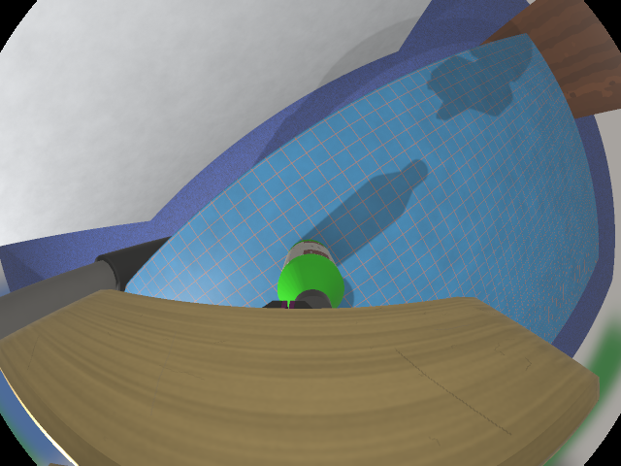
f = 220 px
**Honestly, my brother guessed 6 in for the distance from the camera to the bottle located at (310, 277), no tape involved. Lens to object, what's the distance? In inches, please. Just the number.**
7.3

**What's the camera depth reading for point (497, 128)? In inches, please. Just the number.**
11.7

